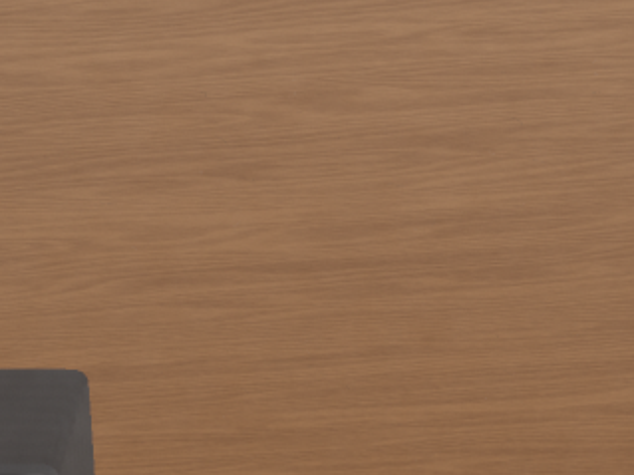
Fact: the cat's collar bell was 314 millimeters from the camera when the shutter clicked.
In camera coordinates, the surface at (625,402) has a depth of 1075 millimeters.
